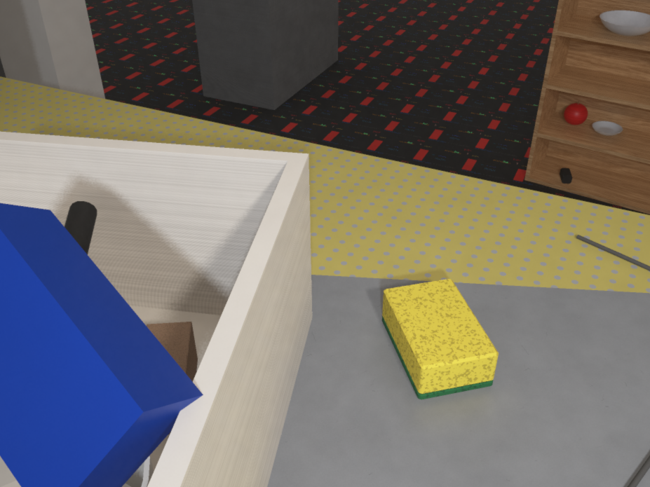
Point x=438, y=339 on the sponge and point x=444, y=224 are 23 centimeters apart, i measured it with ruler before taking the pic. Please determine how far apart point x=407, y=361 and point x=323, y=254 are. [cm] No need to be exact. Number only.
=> 18
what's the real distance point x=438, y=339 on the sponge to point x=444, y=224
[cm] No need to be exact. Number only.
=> 23
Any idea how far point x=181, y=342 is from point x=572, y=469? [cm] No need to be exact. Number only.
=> 31
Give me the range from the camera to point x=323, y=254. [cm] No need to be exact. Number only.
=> 71
